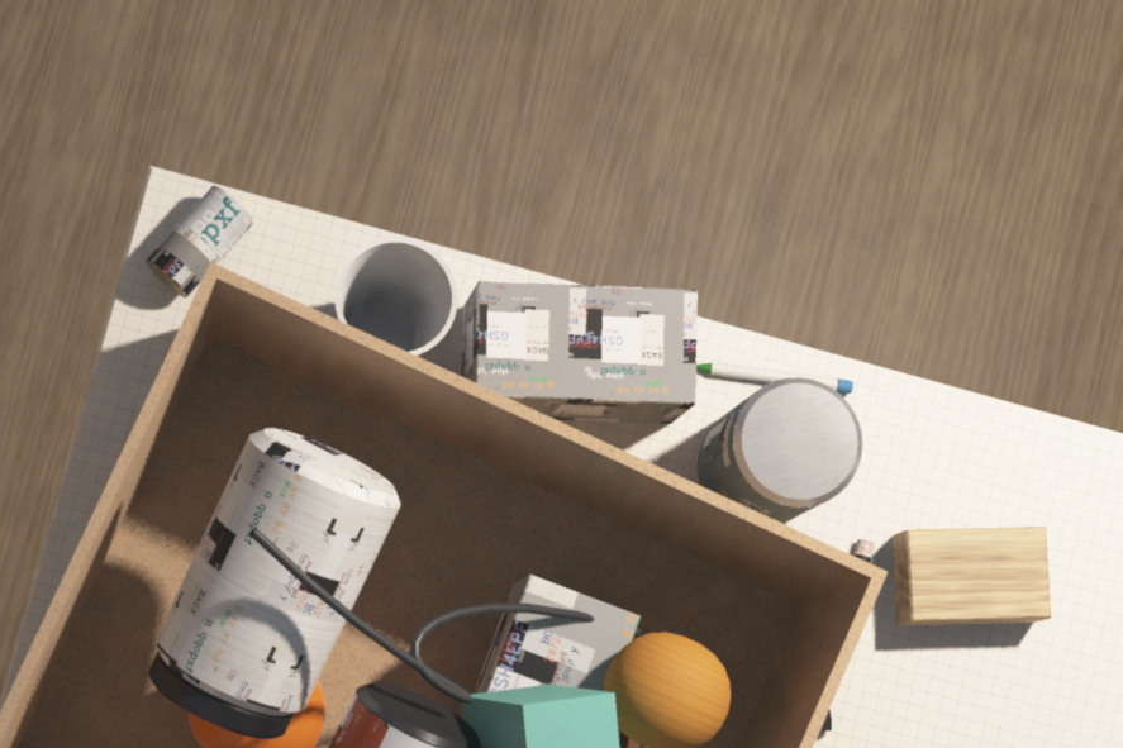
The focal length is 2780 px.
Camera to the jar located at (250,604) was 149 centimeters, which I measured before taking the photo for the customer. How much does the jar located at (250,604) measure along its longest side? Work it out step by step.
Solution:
Depth = 149.0 cm (given)
Opposite edges: (206, 721), (334, 450)
Apparent span = sqrt((334 - 206)^2 + (721 - 450)^2) = 300 px
True span = depth * apparent span / focal length = 149.0 * 300 / 2780 = 16.1 cm
